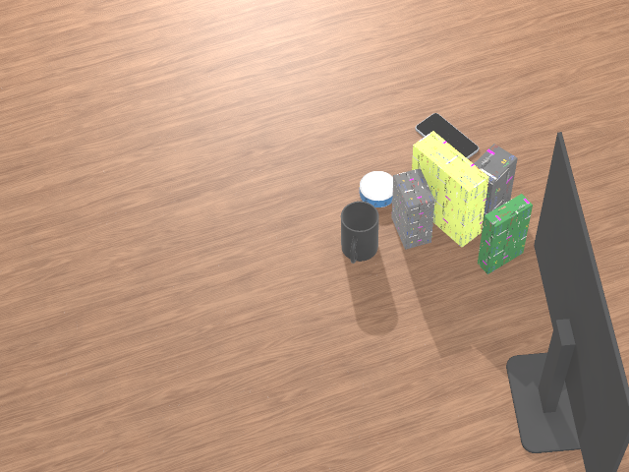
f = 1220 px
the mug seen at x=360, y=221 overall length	0.13 m
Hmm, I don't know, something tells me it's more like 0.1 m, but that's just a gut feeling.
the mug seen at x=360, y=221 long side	0.13 m
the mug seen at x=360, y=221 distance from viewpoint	2.69 m
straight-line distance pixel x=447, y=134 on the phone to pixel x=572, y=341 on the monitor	0.79 m
